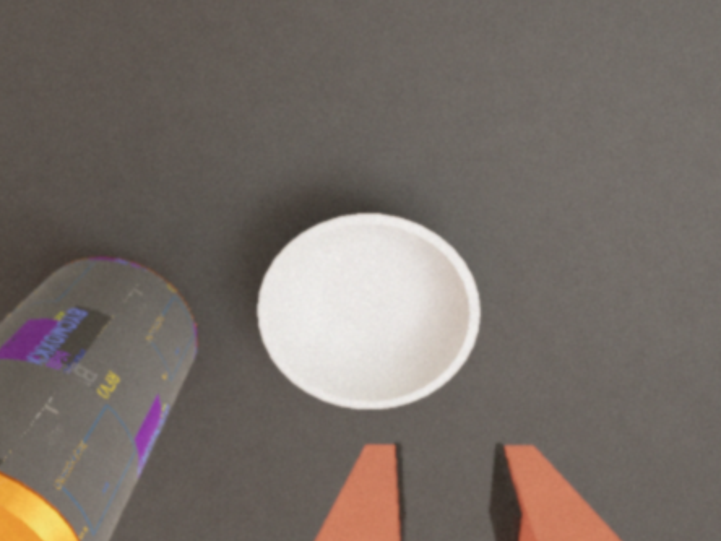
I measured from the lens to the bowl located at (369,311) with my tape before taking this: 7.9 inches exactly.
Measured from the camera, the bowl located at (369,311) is 7.9 inches away.
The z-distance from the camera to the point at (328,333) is 8 inches.
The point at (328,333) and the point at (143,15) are 4.1 inches apart.
